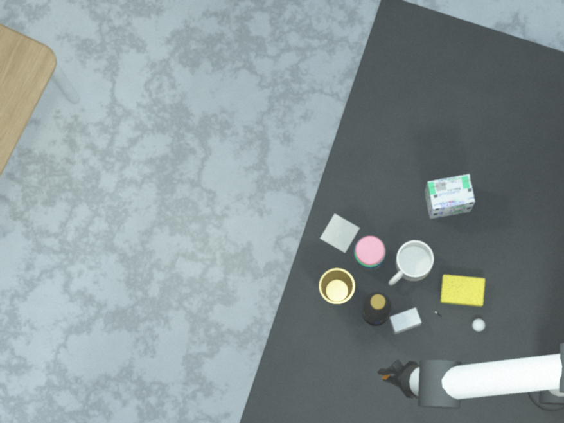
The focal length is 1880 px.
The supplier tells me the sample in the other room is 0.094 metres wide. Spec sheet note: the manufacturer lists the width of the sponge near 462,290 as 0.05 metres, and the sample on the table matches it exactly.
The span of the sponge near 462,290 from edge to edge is 0.05 metres.
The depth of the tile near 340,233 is 3.36 metres.
